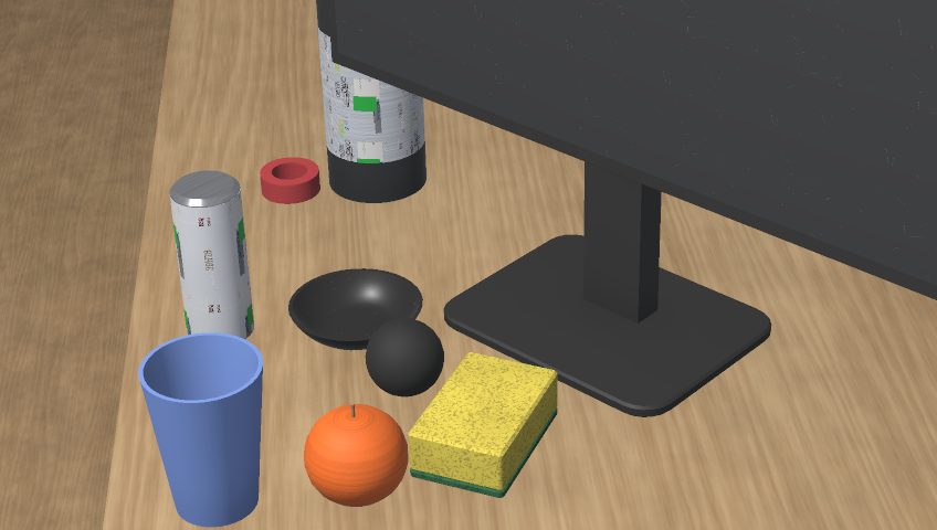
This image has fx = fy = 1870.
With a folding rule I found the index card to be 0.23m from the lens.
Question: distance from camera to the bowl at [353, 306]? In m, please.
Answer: around 1.5m

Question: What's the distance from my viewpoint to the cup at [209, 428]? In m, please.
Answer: around 1.22m

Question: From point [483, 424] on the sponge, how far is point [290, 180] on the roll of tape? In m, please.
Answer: around 0.43m

